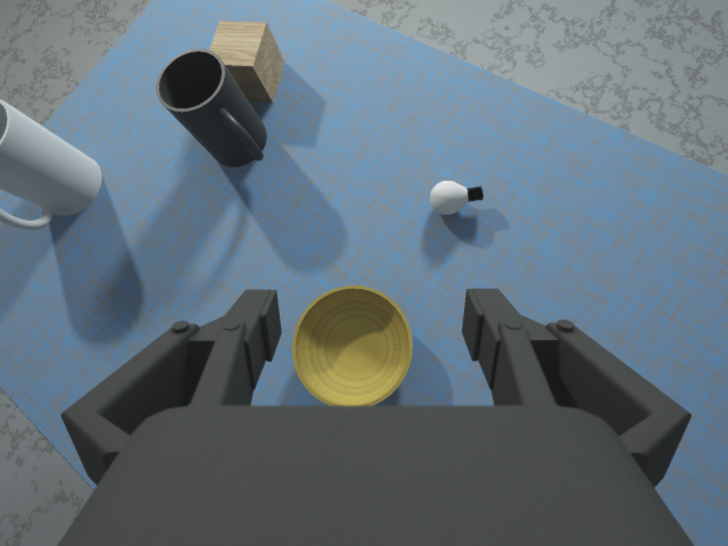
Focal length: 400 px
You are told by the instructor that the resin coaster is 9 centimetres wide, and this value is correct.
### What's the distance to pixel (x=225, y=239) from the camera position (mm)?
Close to 429 millimeters.

